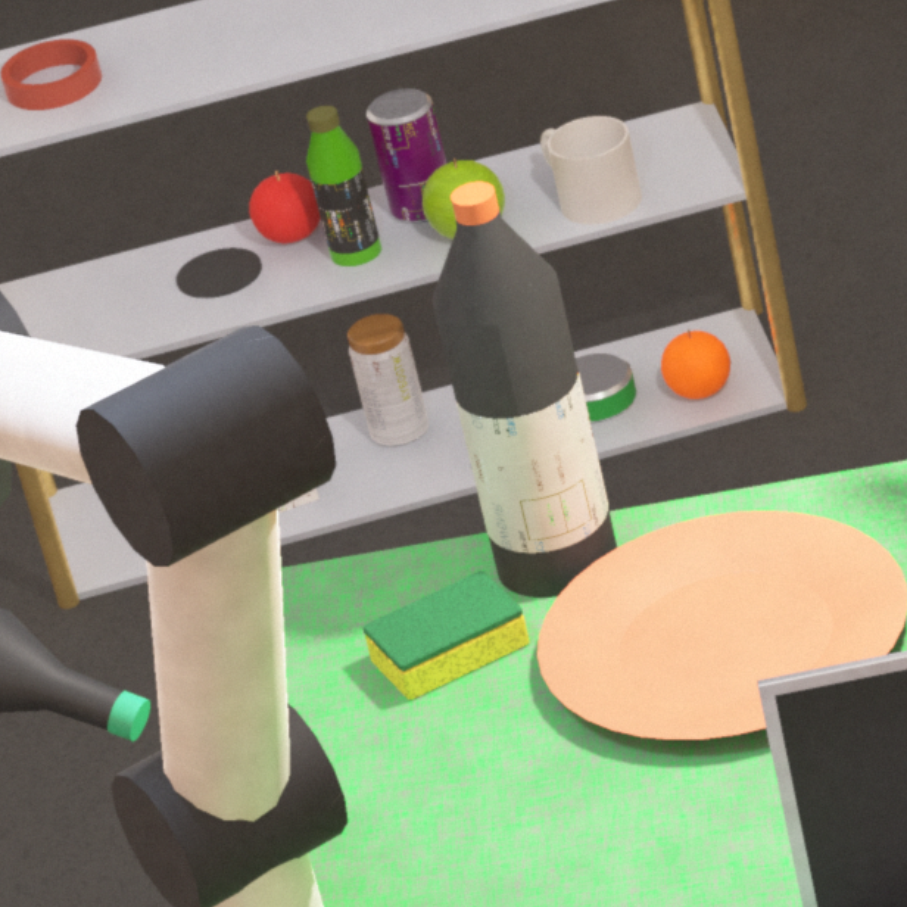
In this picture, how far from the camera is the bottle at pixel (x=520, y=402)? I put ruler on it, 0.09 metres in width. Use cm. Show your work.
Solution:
Physical size = 9.0 cm (your figure)
Endpoints: (457, 403), (578, 374)
Size in the image = √((578 - 457)² + (403 - 374)²) = 124 px
Focal length ≈ 4660 px
Distance from the camera = focal length × physical size / size in the image = 4660 × 9.0 / 124 = 338.2 cm
